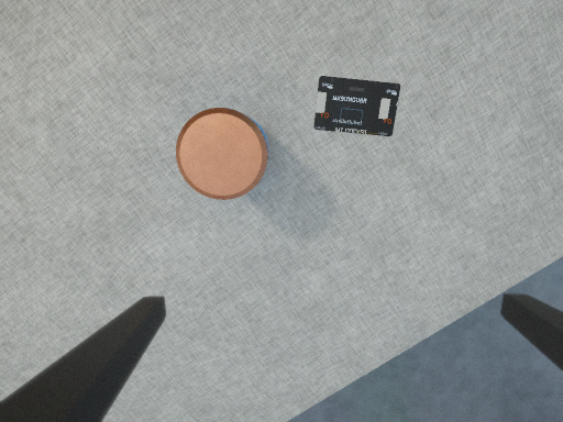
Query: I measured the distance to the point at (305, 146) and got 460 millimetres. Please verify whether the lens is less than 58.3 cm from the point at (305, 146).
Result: Yes
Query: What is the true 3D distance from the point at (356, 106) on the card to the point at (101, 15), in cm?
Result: 34.7 cm
